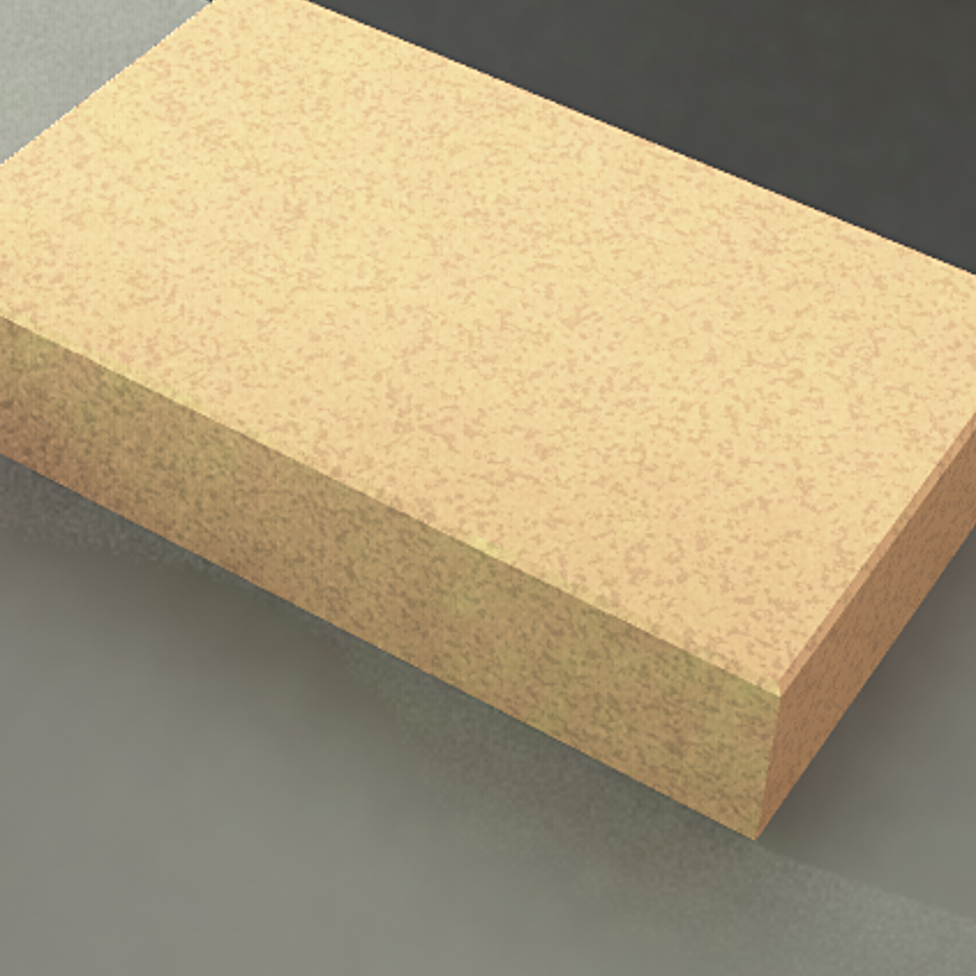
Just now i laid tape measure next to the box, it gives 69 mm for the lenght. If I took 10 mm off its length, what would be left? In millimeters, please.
59 mm
